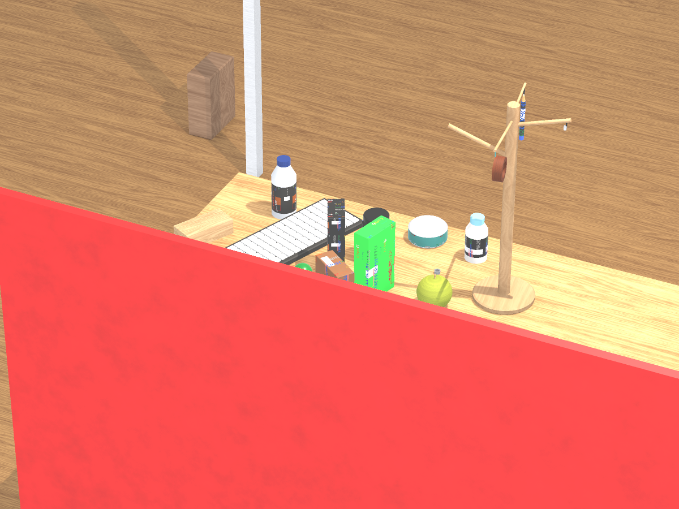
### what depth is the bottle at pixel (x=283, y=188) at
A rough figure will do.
5.1 metres

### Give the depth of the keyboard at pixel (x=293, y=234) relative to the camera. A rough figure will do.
5.1 metres

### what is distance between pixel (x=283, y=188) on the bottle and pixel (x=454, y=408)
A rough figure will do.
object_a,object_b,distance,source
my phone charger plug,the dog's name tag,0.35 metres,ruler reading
1.1 metres

